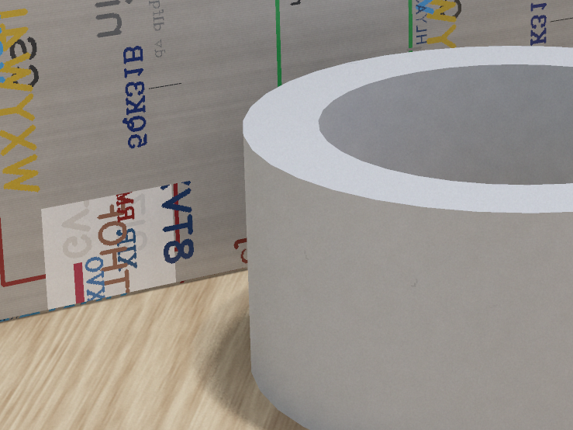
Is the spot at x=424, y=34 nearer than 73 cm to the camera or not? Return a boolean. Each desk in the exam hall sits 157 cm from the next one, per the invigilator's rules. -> true
